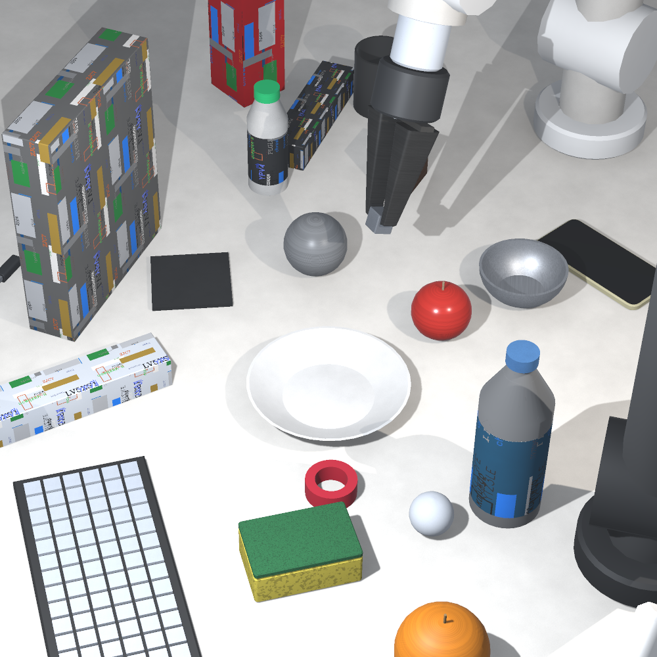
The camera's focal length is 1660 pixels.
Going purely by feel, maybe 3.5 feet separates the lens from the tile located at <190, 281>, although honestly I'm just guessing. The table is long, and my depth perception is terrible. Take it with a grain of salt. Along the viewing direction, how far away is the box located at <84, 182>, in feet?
5.6
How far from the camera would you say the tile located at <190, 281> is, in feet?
6.1
